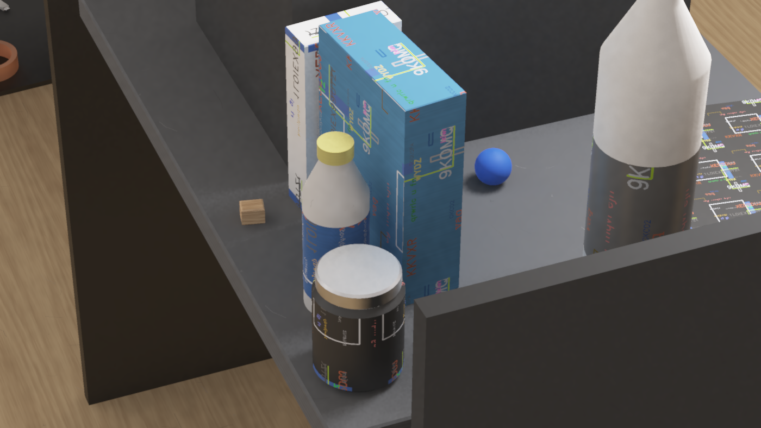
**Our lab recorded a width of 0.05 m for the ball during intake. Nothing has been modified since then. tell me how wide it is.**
0.05 m

